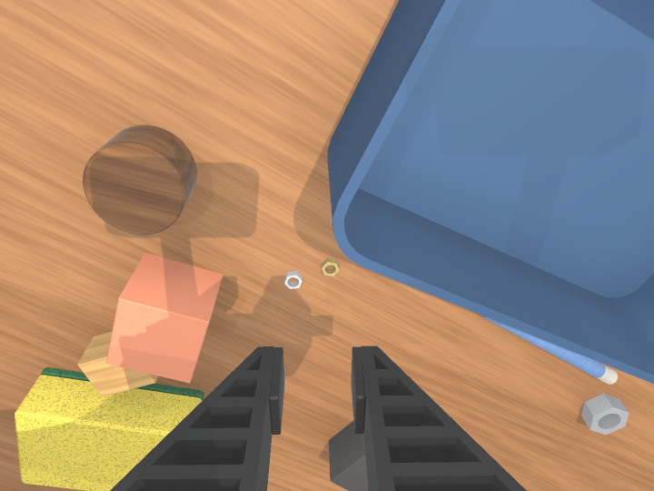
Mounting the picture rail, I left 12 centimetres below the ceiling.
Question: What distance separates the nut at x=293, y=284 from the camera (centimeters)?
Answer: The depth of the nut at x=293, y=284 is 30 centimetres.

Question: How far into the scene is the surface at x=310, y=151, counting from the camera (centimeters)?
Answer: The camera sees the surface at x=310, y=151 at a depth of 26 centimetres.

